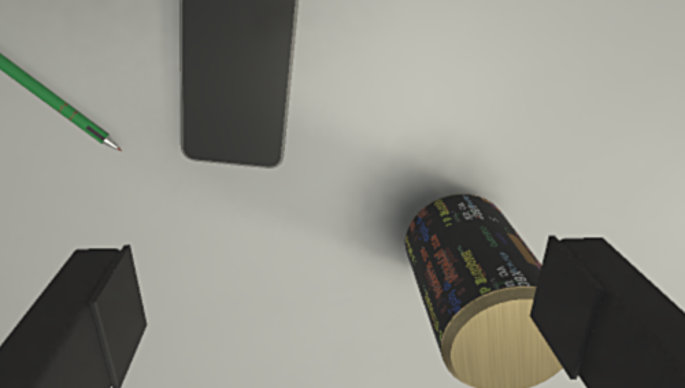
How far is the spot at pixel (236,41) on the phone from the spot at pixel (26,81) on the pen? around 13.2 cm
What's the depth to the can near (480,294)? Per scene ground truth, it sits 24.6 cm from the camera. 24.6 cm
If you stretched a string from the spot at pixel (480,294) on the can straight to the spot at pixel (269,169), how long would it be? around 15.6 cm
